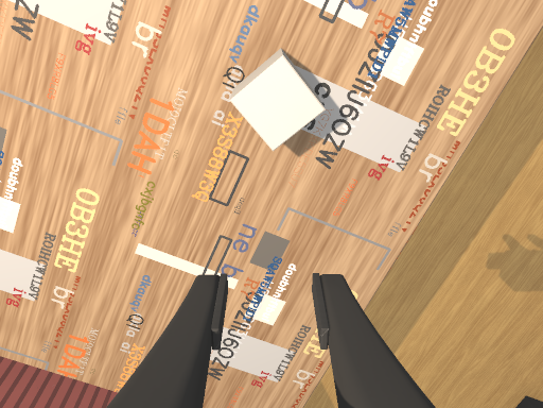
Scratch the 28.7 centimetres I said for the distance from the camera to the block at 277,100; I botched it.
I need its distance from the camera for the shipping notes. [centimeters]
33.5
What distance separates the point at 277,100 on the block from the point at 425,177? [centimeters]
15.8
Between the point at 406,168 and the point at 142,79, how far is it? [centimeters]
23
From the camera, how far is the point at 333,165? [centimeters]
40.6
